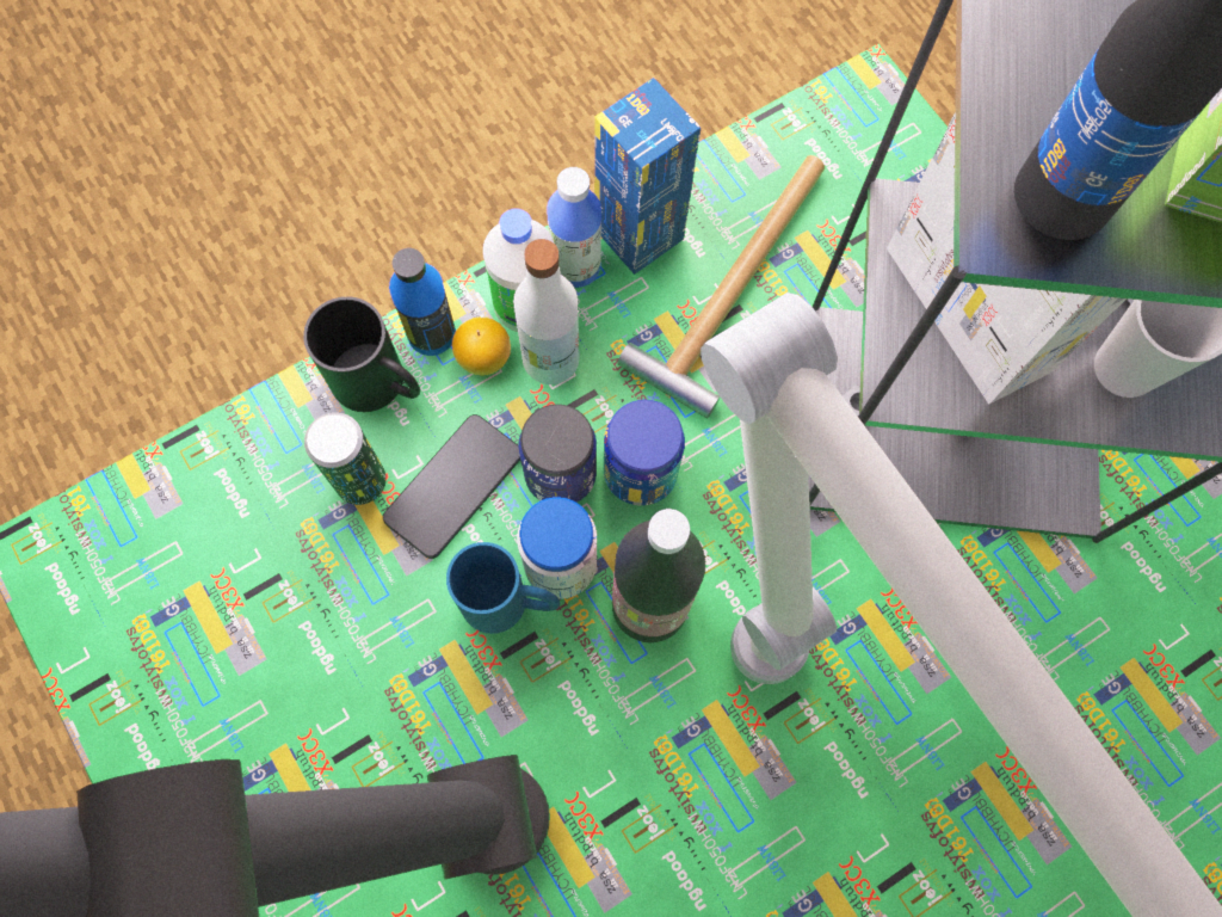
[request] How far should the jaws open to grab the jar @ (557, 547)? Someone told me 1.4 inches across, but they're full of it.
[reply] Approximately 2.7 inches.
